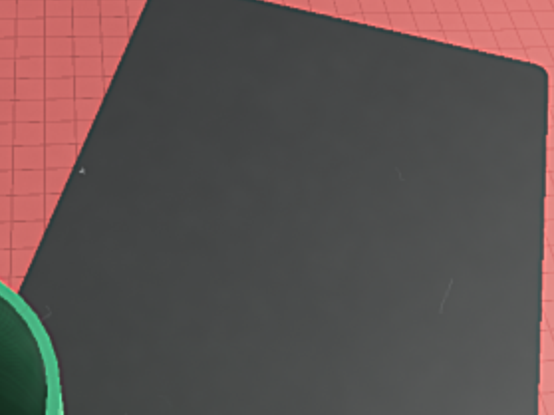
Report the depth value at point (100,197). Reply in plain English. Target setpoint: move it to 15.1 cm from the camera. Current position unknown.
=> 40 cm or so.
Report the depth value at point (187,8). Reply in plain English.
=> About 47.3 cm.
